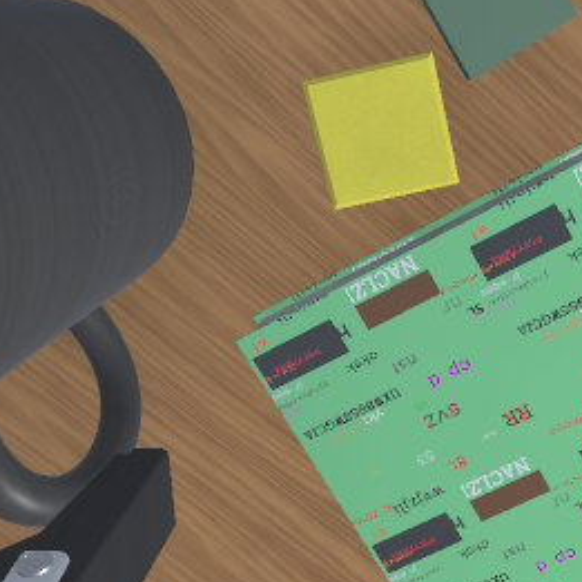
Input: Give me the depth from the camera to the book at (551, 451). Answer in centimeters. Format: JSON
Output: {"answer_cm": 18.9}
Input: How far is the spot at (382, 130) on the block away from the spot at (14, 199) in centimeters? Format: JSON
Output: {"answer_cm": 7.9}
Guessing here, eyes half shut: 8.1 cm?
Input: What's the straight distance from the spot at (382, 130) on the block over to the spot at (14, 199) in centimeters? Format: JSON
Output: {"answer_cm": 7.9}
